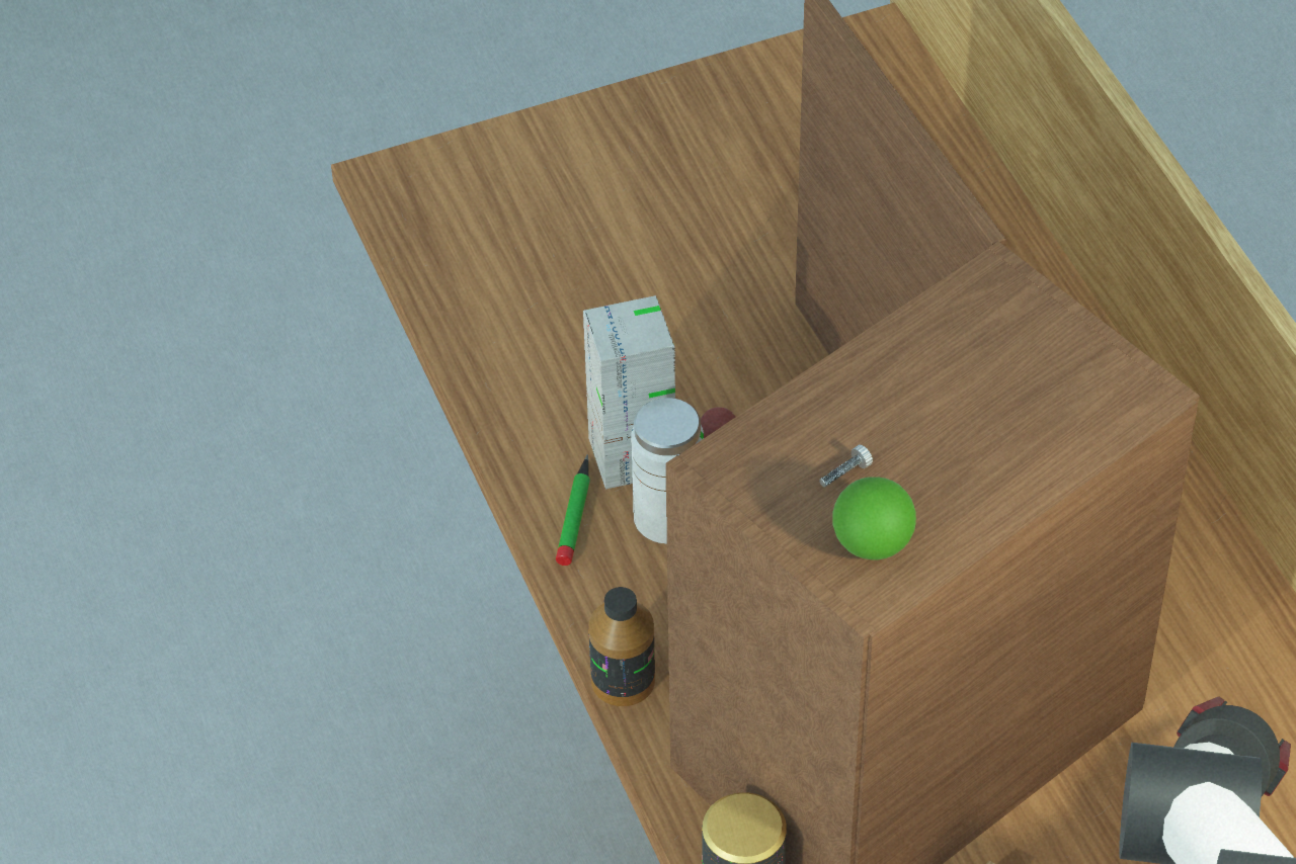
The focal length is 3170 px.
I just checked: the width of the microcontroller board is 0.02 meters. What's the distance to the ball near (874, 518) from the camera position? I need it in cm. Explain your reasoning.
True span ≈ 6.6 cm
Edge pixels: (832, 517), (915, 517)
Span in pixels = 915 - 832 = 83 px
Depth = focal length · true span / span in pixels = 3170 · 6.6 / 83 = 252.1 cm
